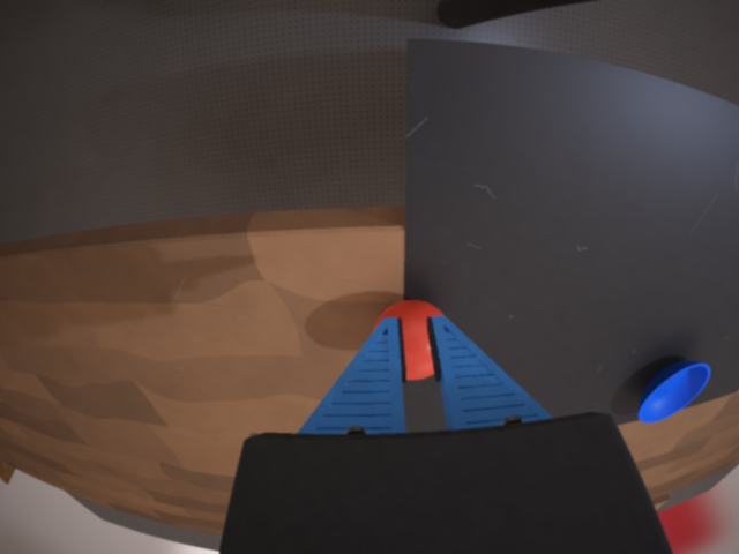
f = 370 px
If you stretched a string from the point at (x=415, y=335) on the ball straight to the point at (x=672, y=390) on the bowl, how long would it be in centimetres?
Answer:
about 29.1 centimeters
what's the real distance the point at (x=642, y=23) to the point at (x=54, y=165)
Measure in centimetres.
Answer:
about 186.9 centimeters
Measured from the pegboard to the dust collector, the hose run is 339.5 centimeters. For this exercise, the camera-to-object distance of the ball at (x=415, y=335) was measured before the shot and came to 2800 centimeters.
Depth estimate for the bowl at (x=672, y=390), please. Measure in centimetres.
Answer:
about 26.1 centimeters
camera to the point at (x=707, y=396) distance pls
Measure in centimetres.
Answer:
about 28.4 centimeters
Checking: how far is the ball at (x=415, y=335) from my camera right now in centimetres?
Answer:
That 2800 centimeters doesn't fit this picture. I'd estimate 17.6 centimeters.
